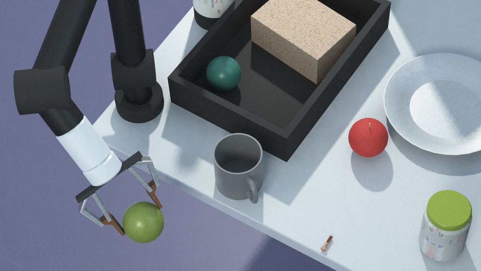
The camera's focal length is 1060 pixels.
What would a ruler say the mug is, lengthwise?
roughly 0.12 m
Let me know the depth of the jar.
roughly 1.71 m
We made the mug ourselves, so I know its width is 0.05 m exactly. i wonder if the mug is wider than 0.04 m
yep
